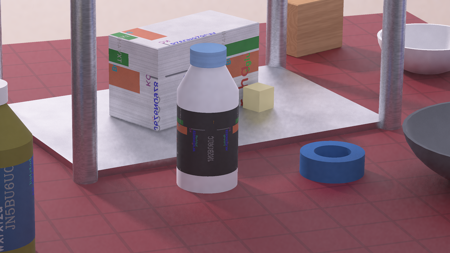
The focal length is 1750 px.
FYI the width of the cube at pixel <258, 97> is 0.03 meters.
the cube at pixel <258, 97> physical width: 0.03 meters
